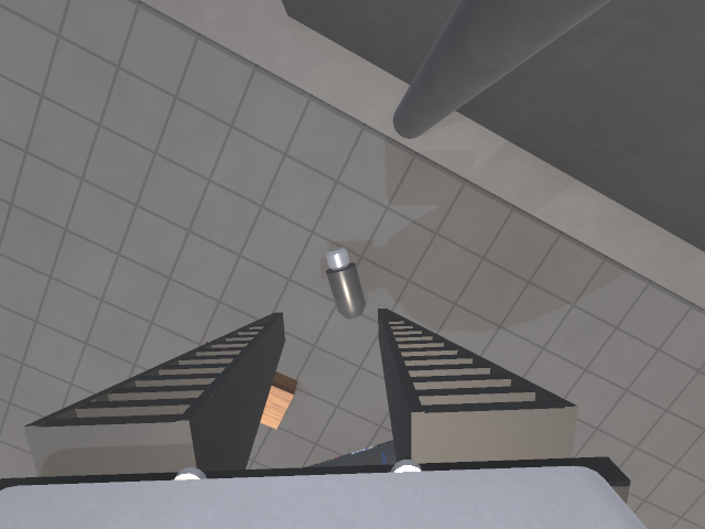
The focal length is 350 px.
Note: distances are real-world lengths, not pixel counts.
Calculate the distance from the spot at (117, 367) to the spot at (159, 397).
26.9 cm
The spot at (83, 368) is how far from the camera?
28.6 cm
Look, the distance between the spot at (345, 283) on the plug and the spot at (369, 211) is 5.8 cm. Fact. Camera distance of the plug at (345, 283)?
25.3 cm
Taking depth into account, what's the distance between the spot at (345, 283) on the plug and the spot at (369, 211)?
5.8 cm
